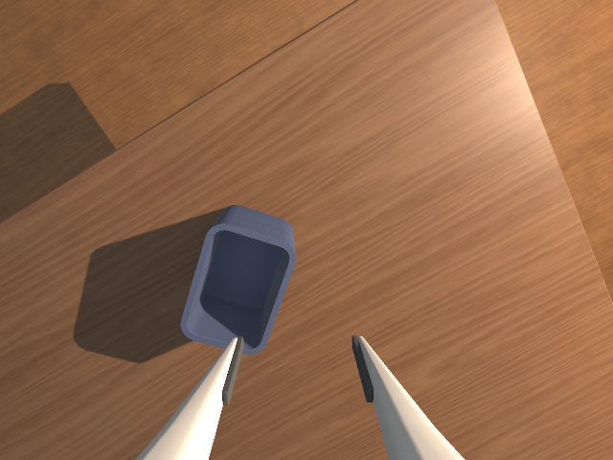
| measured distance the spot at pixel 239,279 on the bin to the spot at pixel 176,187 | 11.6cm |
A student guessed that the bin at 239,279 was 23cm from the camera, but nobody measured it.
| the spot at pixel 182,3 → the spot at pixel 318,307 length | 95.5cm |
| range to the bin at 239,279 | 40.9cm |
